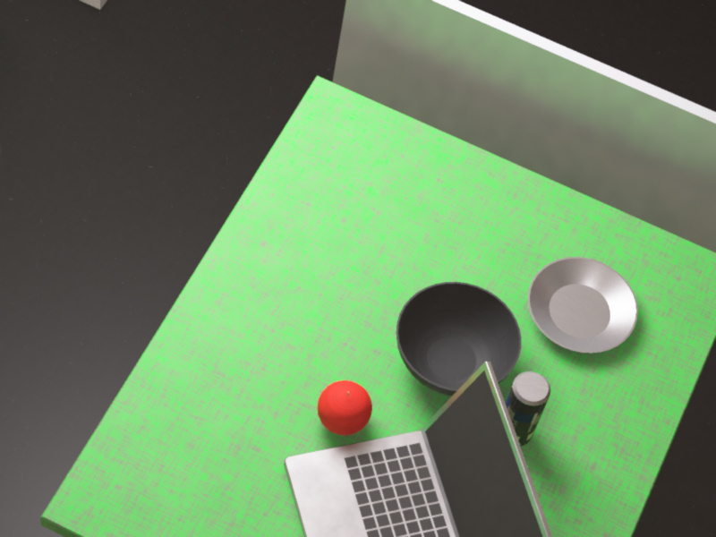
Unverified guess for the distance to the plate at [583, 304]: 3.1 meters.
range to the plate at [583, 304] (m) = 2.8
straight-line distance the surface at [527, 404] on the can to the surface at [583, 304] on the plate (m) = 0.3
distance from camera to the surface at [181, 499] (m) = 2.6
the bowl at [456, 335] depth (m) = 2.8
